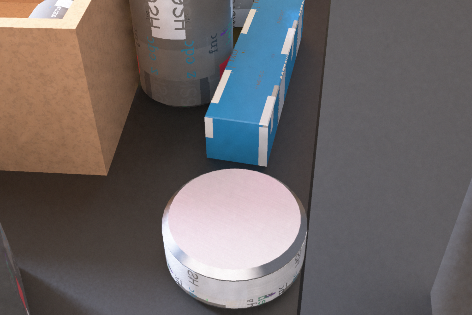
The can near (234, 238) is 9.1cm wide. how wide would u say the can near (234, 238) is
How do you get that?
Actual span = 9.1 cm, as given
There's nothing to calculate: the width is 9.1 cm.
